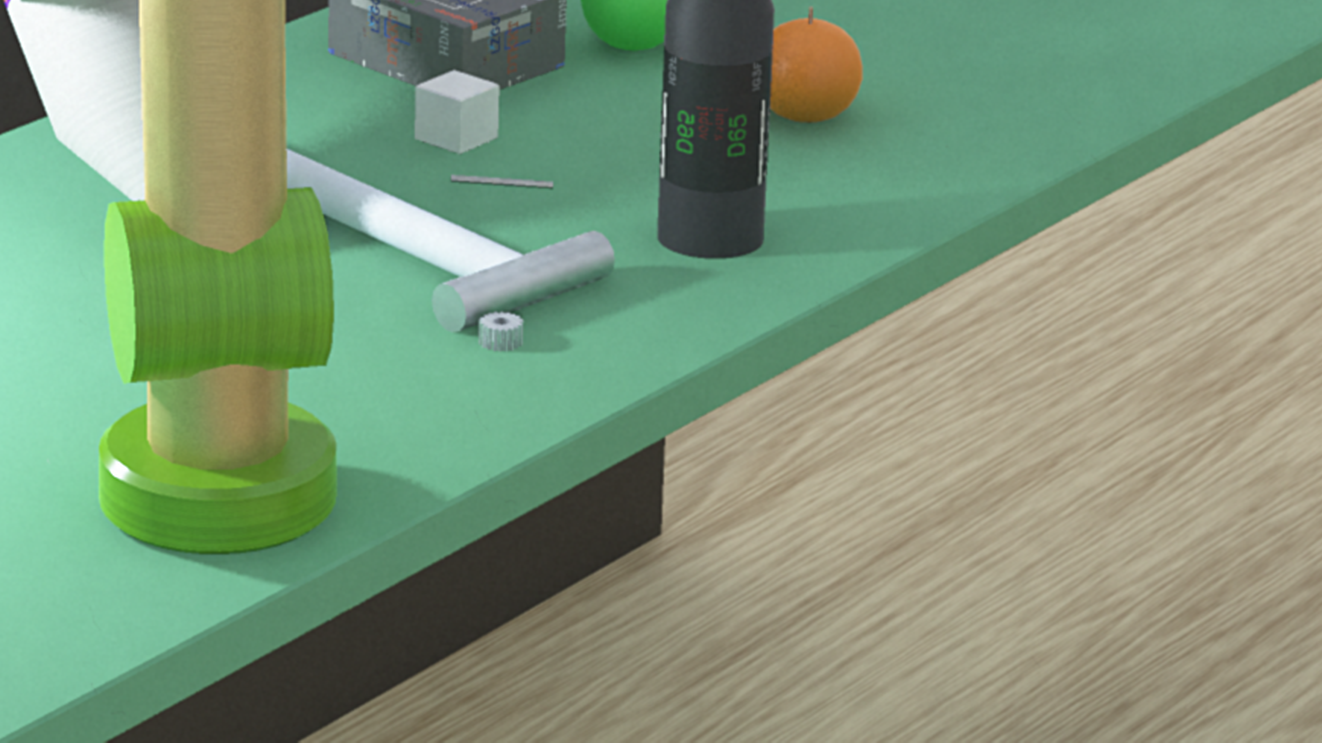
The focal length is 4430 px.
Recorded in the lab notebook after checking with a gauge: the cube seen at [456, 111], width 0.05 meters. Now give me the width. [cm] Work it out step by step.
True size ≈ 5.0 cm, as given
So the width is 5.0 cm.
